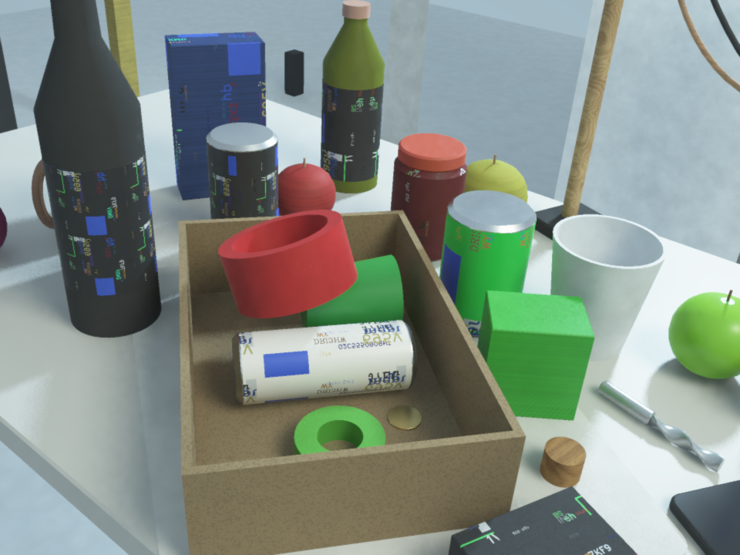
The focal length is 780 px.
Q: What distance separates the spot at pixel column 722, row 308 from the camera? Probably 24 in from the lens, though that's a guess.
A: 24.2 in
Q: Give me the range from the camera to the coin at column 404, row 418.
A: 22.6 in
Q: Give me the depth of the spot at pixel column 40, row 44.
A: 165.6 in
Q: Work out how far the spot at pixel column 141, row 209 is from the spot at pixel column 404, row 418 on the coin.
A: 10.3 in
